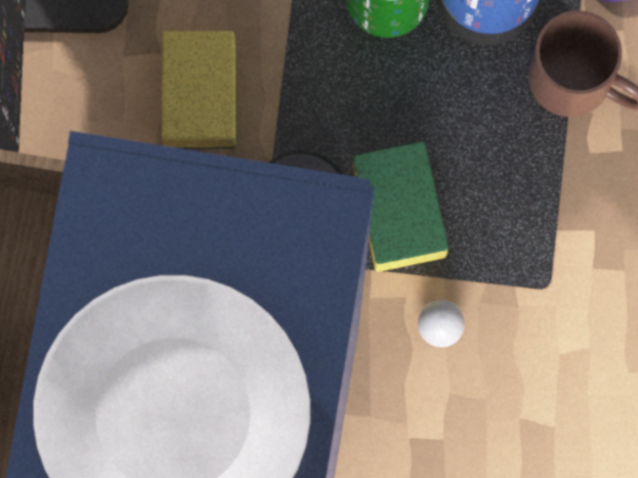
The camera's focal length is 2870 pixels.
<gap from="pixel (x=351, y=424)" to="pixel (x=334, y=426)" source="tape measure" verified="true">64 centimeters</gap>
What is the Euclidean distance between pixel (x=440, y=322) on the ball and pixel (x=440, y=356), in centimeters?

5 cm

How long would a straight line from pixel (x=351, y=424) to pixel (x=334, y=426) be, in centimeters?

64 cm

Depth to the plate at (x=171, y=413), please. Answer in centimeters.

194 cm

